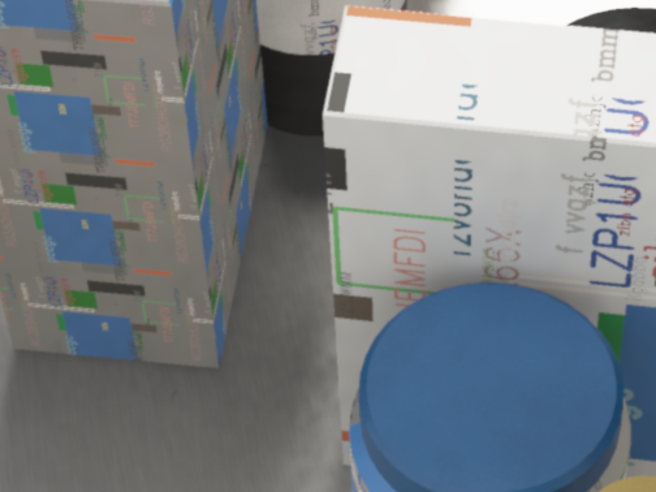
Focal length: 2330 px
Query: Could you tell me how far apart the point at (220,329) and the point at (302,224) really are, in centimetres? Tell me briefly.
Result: 5.5 cm
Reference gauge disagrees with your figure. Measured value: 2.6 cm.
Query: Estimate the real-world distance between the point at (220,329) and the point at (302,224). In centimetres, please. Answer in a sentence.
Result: No need to estimate: it's 2.6 cm.
